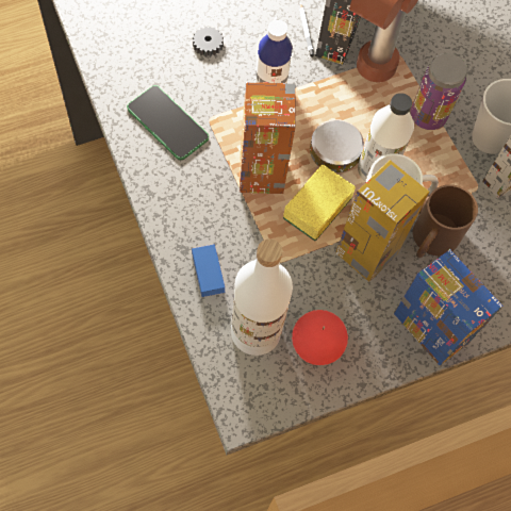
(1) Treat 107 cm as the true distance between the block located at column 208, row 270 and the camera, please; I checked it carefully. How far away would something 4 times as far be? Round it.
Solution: 428 cm
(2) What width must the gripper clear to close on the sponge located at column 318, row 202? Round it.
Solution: 6 cm
